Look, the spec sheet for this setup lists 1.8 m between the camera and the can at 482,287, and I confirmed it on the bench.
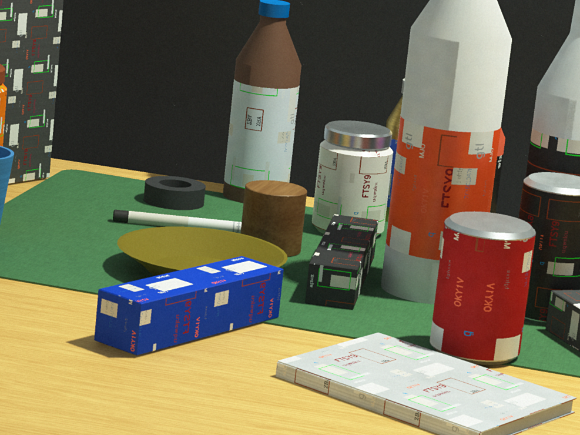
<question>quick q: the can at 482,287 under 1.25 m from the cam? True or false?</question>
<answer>false</answer>
